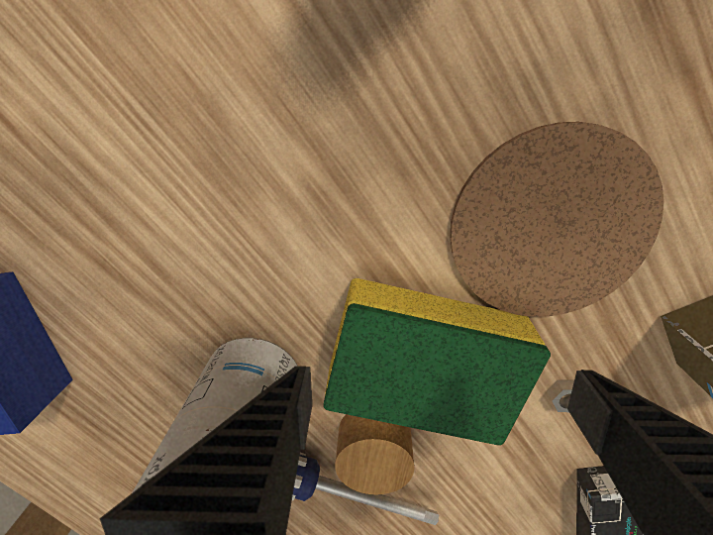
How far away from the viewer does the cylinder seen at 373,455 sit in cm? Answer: 22.8 cm.
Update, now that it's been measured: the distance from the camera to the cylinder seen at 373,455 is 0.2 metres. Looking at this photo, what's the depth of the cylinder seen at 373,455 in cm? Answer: 20 cm.
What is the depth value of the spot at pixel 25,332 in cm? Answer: 19.3 cm.
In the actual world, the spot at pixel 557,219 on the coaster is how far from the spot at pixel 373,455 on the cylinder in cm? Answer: 13.5 cm.
